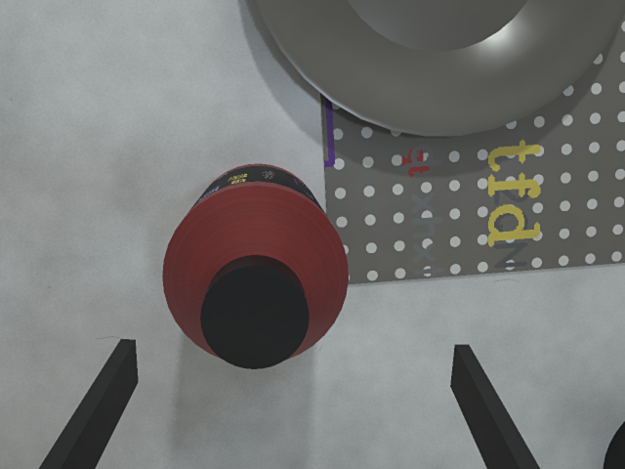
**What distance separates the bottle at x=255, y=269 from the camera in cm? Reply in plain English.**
The distance between the lens and the bottle at x=255, y=269 is 16.2 cm.

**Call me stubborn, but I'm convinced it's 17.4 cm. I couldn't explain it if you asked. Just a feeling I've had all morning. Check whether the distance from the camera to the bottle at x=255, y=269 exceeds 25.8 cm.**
no

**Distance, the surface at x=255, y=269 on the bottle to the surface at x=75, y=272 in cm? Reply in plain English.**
Measured in 3D, the distance from the surface at x=255, y=269 on the bottle to the surface at x=75, y=272 is 17 cm.

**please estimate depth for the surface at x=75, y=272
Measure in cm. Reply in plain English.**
Relative to the camera, the surface at x=75, y=272 sits at a depth of 29.7 cm.

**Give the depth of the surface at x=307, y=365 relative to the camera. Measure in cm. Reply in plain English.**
The range from the camera to the surface at x=307, y=365 is 31.7 cm.

